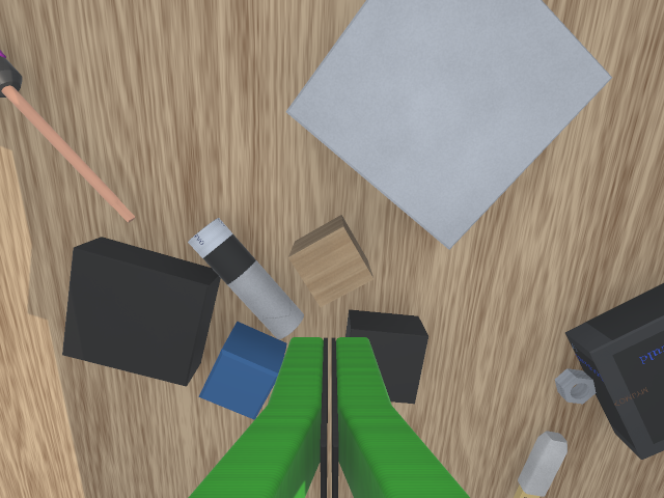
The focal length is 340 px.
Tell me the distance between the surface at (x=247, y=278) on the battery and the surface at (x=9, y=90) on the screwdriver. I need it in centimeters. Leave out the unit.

12.7

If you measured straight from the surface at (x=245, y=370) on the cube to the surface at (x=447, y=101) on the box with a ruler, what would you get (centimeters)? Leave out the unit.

14.2

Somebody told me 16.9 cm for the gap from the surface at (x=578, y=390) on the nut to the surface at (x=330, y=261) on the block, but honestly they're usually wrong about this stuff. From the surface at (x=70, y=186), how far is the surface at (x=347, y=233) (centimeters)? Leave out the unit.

13.7

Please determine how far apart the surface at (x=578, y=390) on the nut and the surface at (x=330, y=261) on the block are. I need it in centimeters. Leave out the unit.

16.6

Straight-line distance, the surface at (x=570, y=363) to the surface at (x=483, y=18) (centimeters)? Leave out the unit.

18.4

